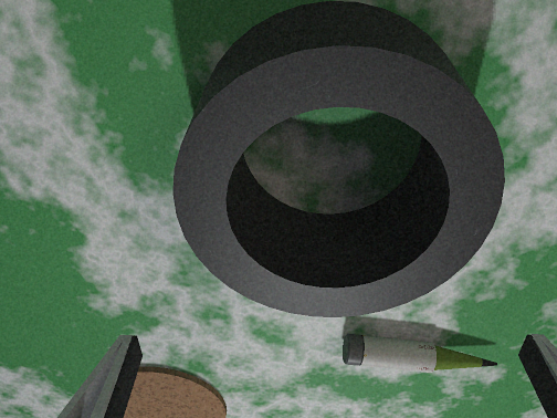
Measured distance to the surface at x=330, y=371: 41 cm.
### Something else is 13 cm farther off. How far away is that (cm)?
54

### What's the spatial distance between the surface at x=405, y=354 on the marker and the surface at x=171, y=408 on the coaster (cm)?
23

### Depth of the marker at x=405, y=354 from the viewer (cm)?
36

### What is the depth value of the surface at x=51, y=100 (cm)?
27

